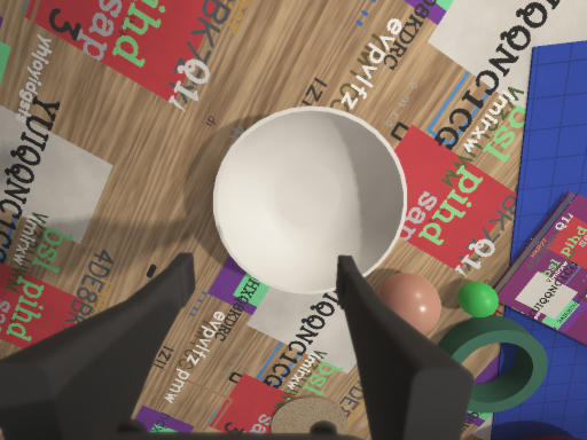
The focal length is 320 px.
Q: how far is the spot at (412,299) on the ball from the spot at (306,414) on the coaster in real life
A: Around 0.202 m, point to point.
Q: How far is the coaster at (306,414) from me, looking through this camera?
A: I'd estimate 0.364 m.
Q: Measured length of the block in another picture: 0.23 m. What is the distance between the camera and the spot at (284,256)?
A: 0.289 m, roughly.
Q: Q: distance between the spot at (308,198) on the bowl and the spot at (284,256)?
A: roughly 0.056 m
